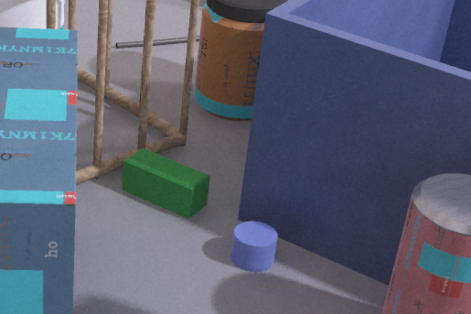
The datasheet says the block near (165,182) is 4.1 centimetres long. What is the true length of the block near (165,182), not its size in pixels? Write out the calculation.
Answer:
Actual size ~ 4.1 cm (as stated)
No estimate is needed, so the answer is 4.1 cm.
